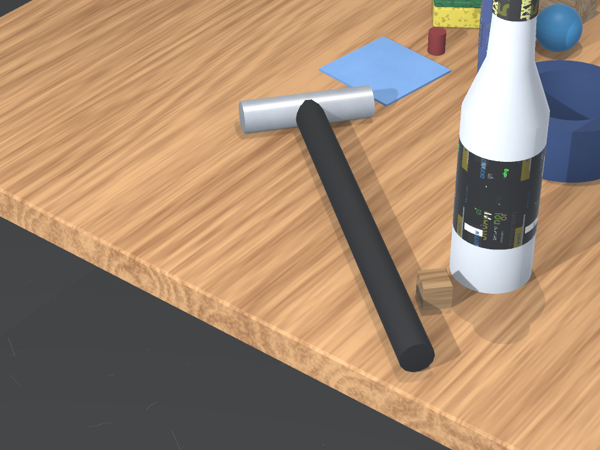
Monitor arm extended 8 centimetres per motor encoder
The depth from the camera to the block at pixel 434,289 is 108 centimetres.
